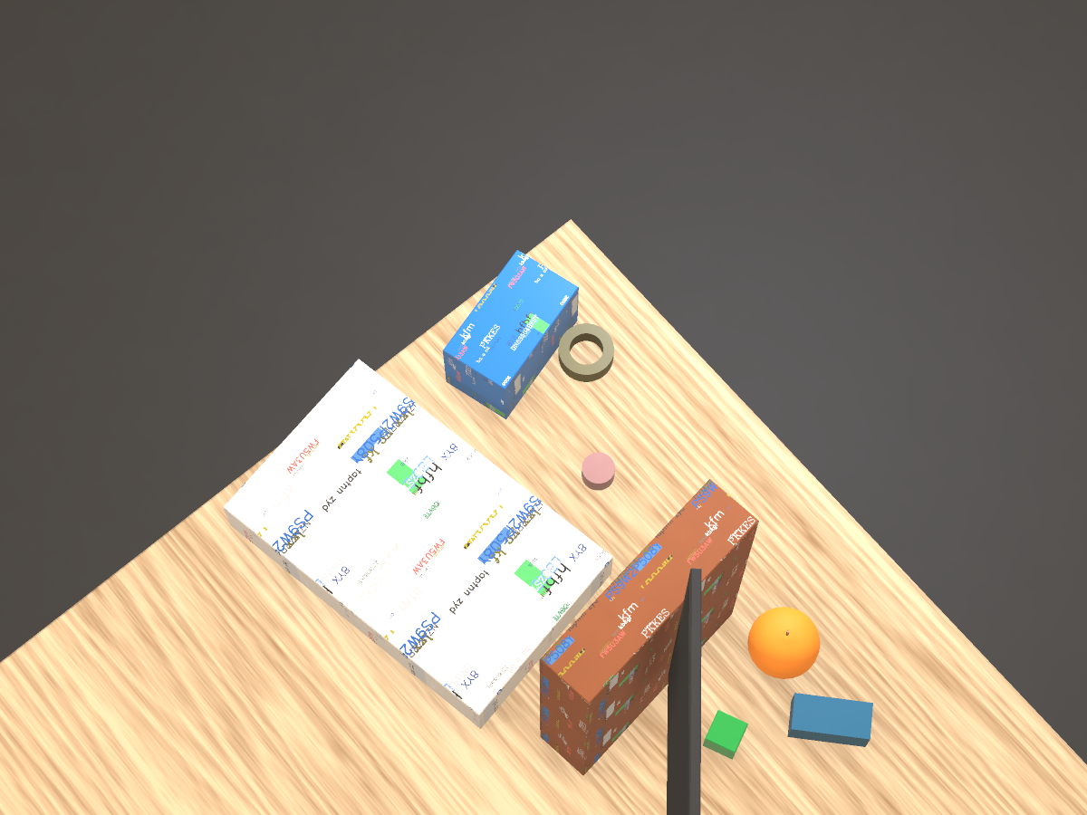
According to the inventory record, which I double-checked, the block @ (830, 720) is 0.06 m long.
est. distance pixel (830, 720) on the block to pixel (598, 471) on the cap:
0.26 m
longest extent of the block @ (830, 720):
0.06 m
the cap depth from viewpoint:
1.76 m
